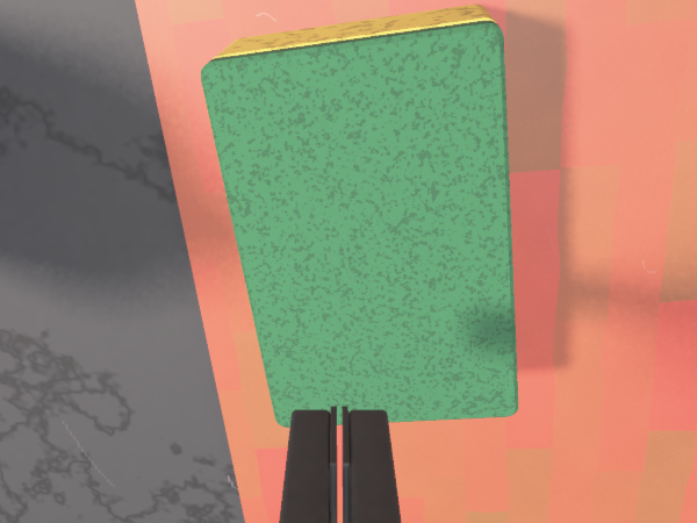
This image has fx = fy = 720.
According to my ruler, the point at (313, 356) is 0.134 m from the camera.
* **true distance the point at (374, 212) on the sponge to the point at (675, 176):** 0.061 m
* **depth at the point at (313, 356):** 0.134 m
